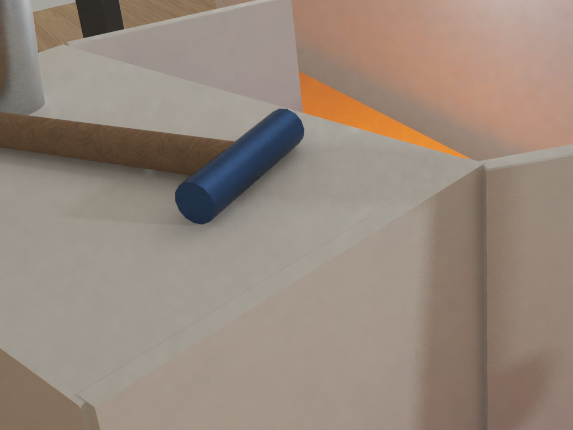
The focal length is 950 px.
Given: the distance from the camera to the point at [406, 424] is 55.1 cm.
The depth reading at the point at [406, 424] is 55.1 cm.
